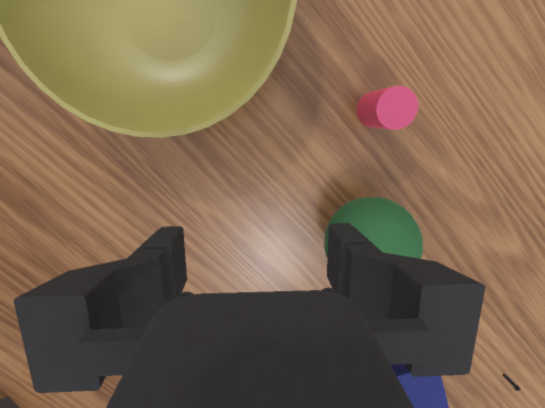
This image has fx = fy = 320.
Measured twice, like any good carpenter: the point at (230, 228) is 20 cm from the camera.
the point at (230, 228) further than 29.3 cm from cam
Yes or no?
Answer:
no
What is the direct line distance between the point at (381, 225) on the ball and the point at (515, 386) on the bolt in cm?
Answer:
around 19.2 cm
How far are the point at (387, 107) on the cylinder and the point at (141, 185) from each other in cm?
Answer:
around 14.2 cm
